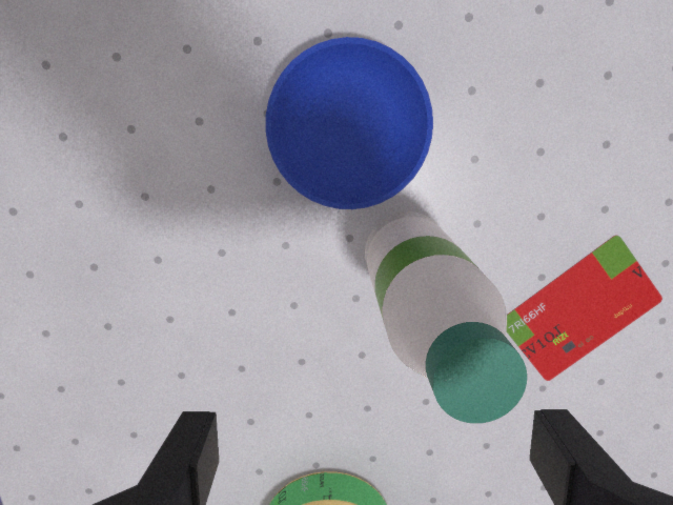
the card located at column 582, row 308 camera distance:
336 mm
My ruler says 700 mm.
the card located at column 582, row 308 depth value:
700 mm
